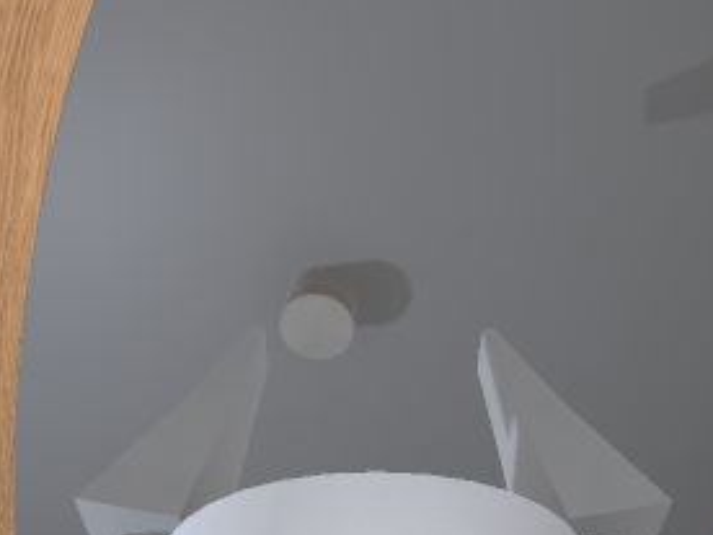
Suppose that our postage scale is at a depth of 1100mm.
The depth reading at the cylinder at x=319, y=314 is 317mm.
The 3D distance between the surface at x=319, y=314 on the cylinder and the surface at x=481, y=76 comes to 162mm.
